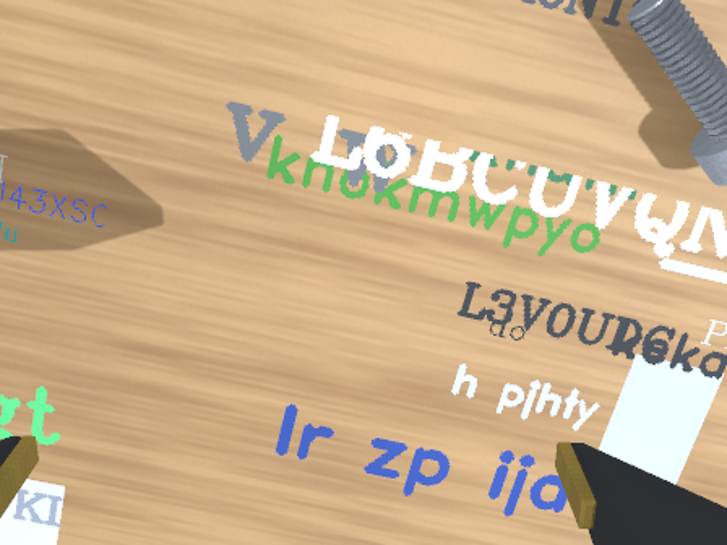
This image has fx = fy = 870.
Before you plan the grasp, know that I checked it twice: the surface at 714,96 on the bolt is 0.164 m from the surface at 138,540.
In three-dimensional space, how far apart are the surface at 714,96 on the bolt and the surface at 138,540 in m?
0.164 m

